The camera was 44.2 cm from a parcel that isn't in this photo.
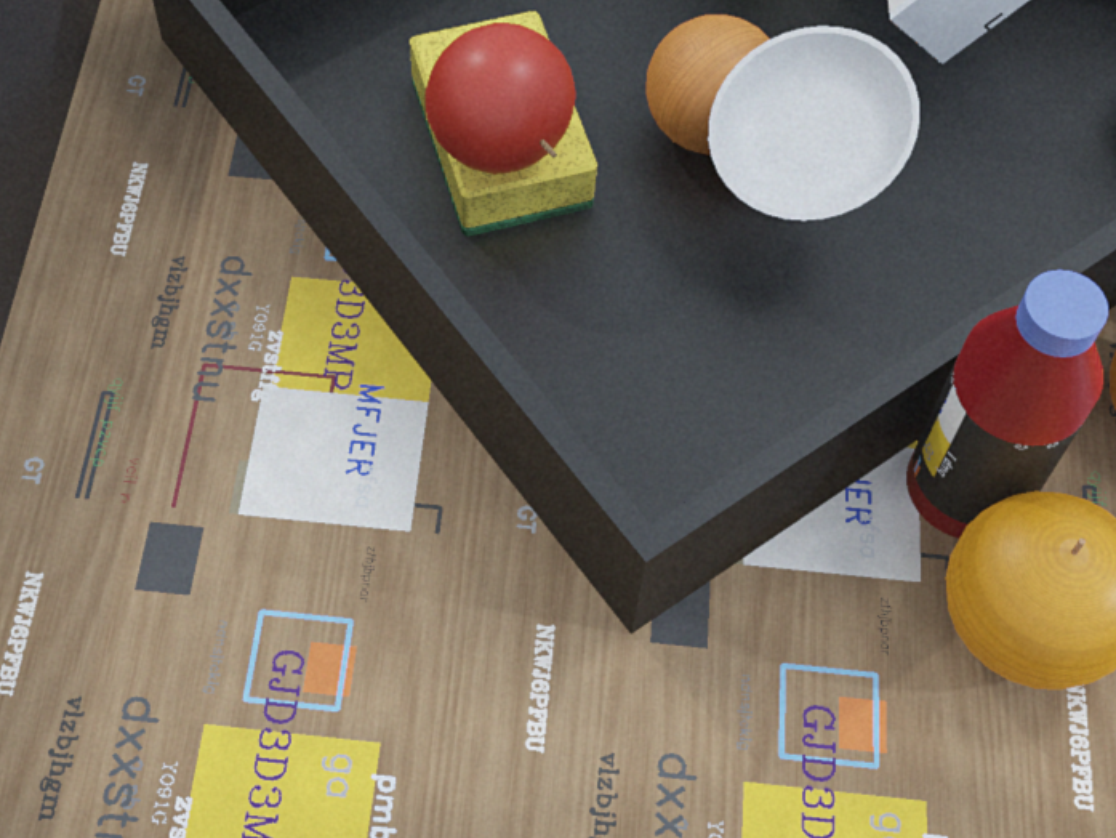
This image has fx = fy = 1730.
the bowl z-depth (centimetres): 79.4
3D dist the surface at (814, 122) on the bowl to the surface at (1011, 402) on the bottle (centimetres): 18.9
